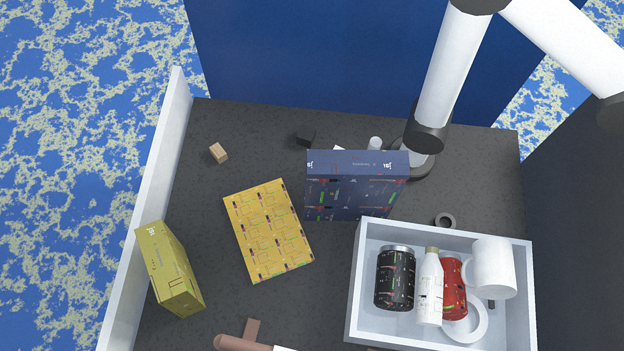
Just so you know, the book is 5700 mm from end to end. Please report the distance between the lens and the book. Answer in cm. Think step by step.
5700 mm can't be right, so I'll go by the picture.
Physical size ≈ 22.6 cm
Edge pixels: (253, 187), (284, 272)
Size in the image = sqrt((284 - 253)^2 + (272 - 187)^2) = 90 px
Focal length ≈ 470 px
Depth = focal length * physical size / size in the image = 470 * 22.6 / 90 = 118.0 cm
